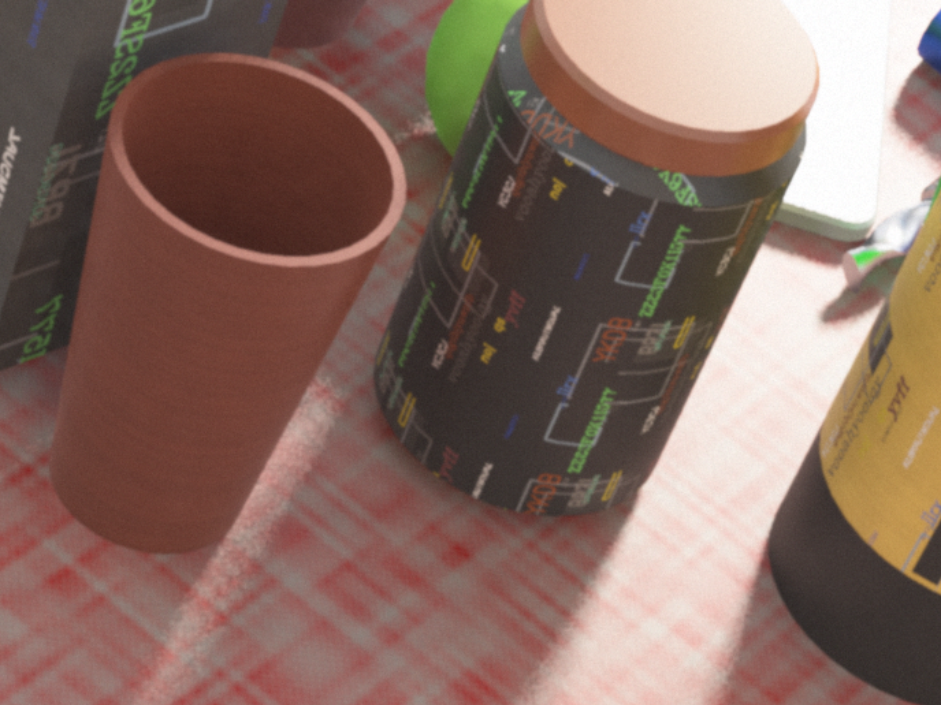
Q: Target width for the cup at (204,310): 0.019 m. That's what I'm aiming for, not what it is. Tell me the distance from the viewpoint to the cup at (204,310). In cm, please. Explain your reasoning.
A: Real size ≈ 6.2 cm
Edges: (82, 283), (339, 329)
Apparent size = √((339 − 82)² + (329 − 283)²) = 261 px
Focal length ≈ 4080 px
Depth = focal length × real size / apparent size = 4080 × 6.2 / 261 = 96.9 cm
